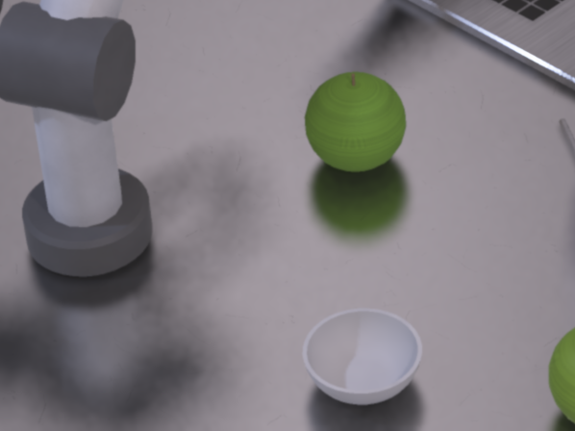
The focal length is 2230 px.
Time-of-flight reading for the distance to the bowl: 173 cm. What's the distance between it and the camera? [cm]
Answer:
173 cm
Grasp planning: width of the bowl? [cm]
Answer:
9 cm
